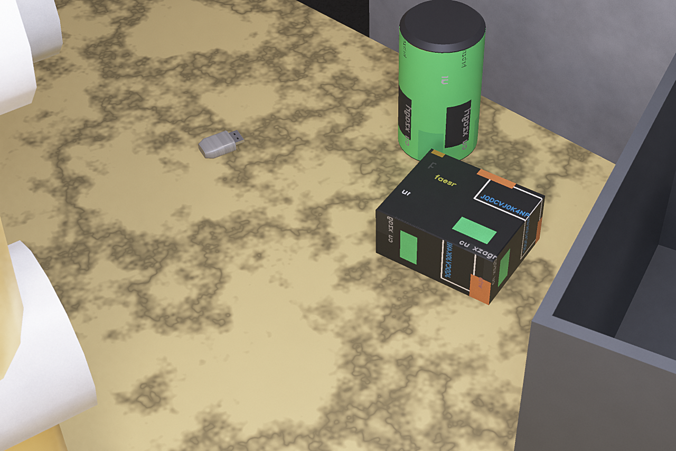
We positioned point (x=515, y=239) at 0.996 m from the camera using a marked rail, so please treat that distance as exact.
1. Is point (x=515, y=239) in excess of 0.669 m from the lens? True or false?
True
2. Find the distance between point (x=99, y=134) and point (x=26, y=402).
About 0.54 m
